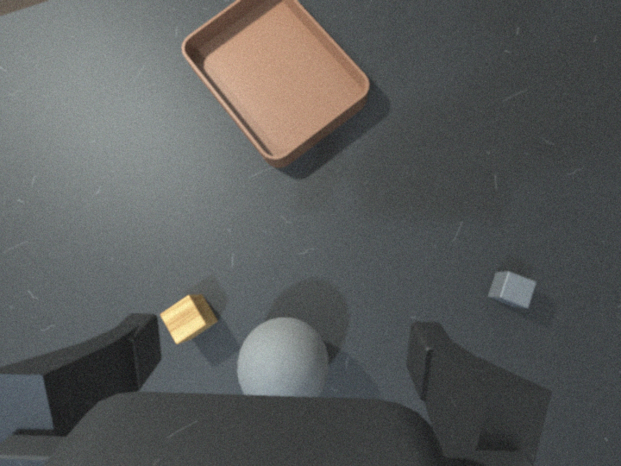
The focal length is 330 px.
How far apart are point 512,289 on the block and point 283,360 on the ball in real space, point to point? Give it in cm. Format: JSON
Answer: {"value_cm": 15}
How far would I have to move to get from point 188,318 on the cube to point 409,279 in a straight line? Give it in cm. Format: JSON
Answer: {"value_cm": 16}
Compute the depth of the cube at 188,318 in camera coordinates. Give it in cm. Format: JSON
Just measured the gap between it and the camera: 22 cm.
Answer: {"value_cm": 22}
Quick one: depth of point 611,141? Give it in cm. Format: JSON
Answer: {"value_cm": 24}
